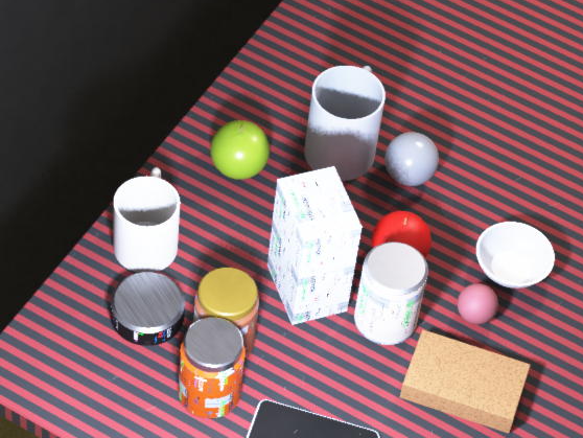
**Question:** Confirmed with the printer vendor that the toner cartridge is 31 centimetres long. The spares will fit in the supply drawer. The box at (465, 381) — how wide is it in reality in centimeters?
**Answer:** 8

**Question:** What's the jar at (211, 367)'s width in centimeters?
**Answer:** 7

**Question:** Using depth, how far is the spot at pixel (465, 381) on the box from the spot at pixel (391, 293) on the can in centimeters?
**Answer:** 14

